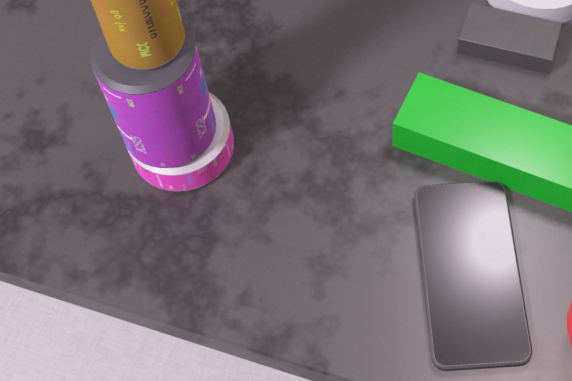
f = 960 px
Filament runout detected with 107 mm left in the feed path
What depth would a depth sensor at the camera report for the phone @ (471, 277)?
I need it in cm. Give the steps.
Real size ≈ 7.4 cm
Endpoints: (422, 281), (519, 270)
Size in pixels = √((519 − 422)² + (281 − 270)²) = 98 px
Distance from the camera = focal length × real size / size in pixels = 960 × 7.4 / 98 = 72.5 cm
